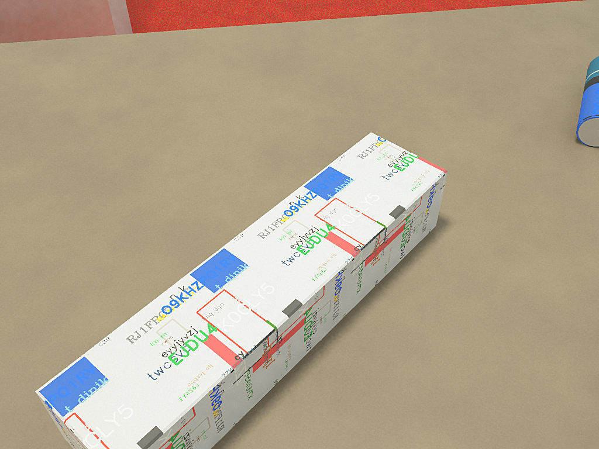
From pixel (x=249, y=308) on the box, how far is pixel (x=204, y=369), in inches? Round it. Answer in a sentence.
The Euclidean distance from pixel (x=249, y=308) on the box to pixel (x=204, y=369) measures 1 in.

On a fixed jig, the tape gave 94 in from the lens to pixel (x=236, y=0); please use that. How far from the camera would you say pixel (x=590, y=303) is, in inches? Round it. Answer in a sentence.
The camera is separated from pixel (x=590, y=303) by 11 in.

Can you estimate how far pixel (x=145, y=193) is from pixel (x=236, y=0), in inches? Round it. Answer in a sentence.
Measured in 3D, the distance from pixel (x=236, y=0) to pixel (x=145, y=193) is 88 in.

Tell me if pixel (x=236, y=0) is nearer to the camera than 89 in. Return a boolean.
false

